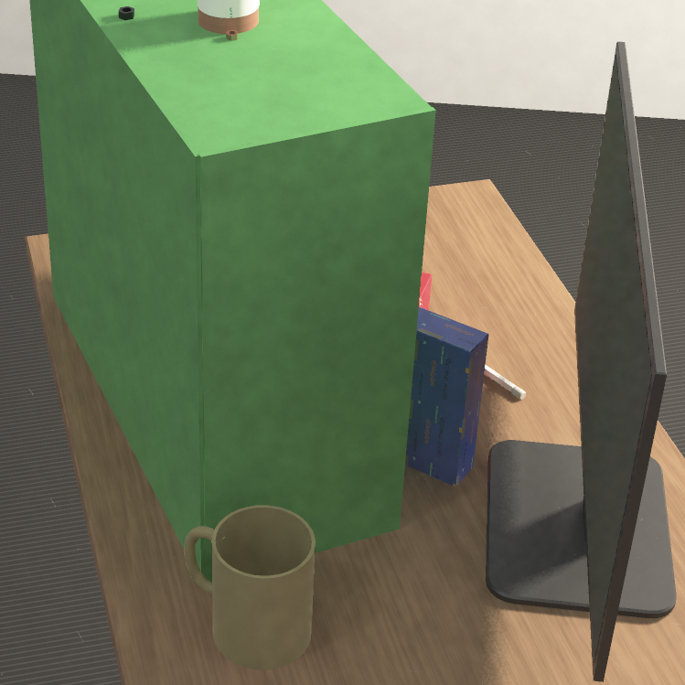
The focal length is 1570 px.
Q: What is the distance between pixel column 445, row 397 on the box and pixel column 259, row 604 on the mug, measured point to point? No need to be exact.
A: 0.3 metres.
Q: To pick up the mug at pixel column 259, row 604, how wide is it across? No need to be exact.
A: 0.1 metres.
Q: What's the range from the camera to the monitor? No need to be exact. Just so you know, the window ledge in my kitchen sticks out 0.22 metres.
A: 1.3 metres.
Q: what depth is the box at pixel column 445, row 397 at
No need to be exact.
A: 1.5 metres.
